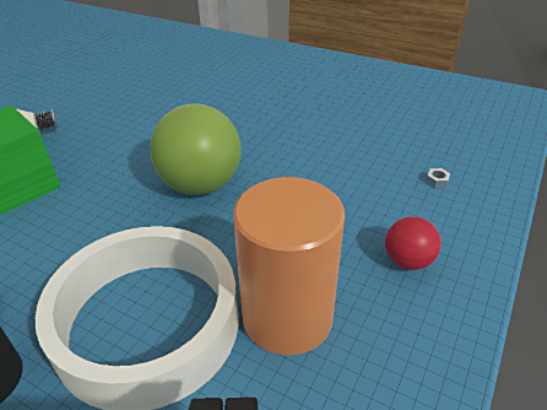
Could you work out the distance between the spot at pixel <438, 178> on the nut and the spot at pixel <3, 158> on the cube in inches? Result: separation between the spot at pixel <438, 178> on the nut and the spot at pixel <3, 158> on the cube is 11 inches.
11 inches
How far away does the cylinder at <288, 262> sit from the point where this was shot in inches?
7.3 inches
